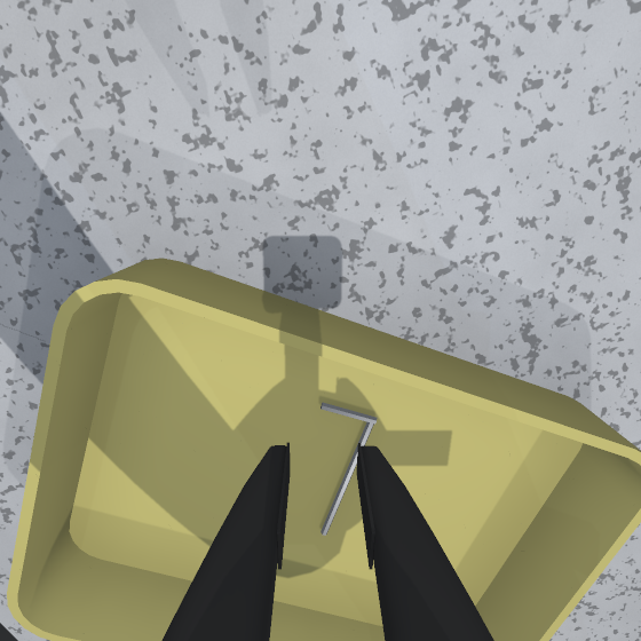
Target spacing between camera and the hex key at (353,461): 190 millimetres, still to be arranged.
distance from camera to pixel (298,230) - 185 millimetres.
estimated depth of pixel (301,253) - 189 millimetres.
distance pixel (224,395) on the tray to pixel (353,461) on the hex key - 80 millimetres.
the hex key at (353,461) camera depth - 219 millimetres.
